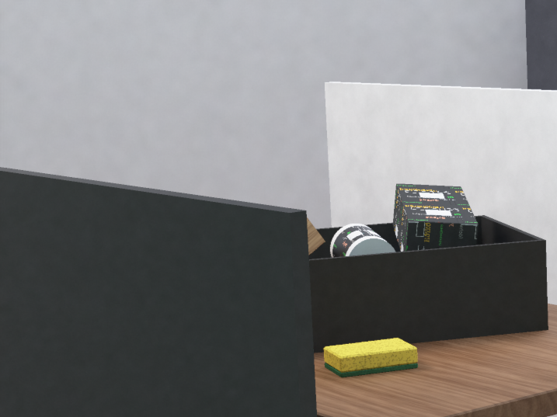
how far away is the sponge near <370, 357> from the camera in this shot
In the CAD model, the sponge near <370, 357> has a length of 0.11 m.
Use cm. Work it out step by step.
Real size ≈ 11.0 cm (as stated)
Opposite edges: (325, 363), (416, 351)
Size in the image = √((416 − 325)² + (363 − 351)²) = 92 px
Focal length ≈ 1700 px
Distance = focal length × real size ÷ size in the image = 1700 × 11.0 ÷ 92 = 203.3 cm
